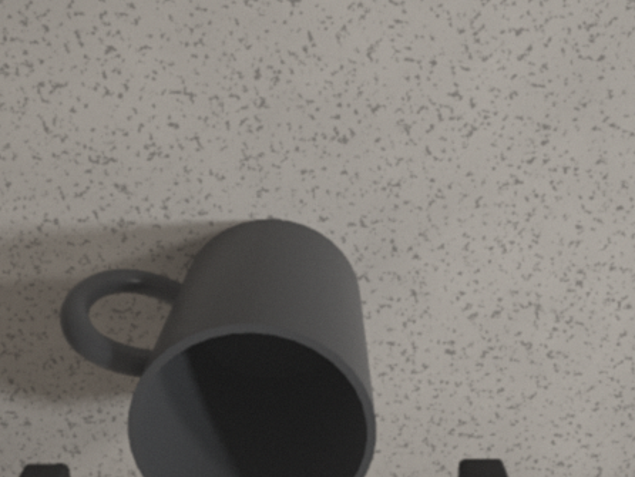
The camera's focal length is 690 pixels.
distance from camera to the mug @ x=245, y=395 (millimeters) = 308
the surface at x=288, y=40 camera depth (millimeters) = 271
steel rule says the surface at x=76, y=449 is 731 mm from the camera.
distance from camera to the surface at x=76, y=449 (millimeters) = 731
